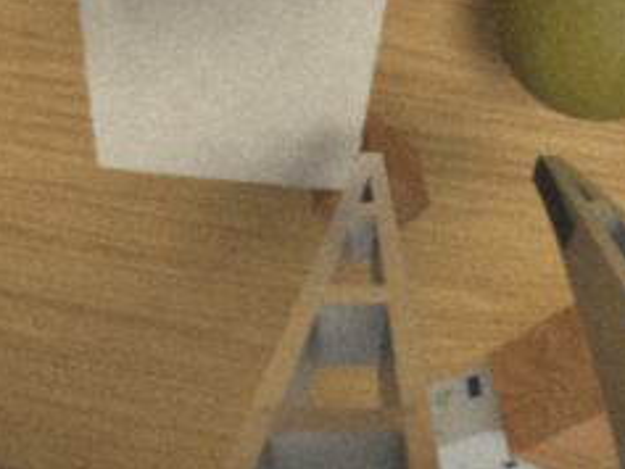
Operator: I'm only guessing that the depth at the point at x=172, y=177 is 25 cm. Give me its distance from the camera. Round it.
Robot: 20 cm
